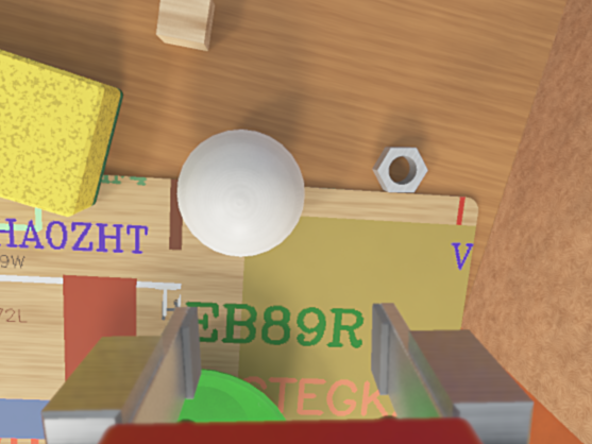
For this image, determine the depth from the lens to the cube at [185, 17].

0.254 m

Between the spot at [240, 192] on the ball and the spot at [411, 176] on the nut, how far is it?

0.117 m

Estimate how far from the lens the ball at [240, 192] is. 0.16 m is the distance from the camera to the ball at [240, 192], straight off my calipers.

0.16 m

